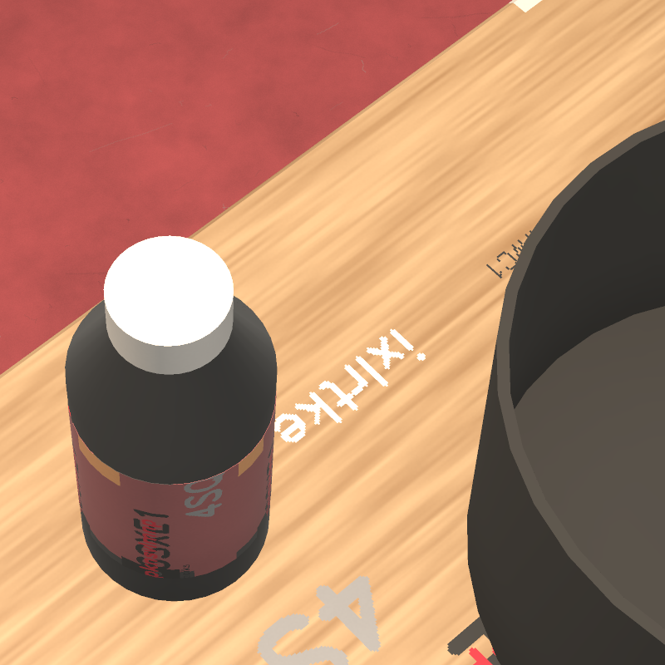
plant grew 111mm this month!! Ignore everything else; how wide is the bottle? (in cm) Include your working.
Depth: about 53.6 cm
Edge pixels: (71, 428), (275, 408)
Apparent span = sqrt((275 - 71)^2 + (428 - 408)^2) = 205 px
Focal length: about 2190 px
Actual span = depth * apparent span / focal length = 53.6 * 205 / 2190 = 5.0 cm
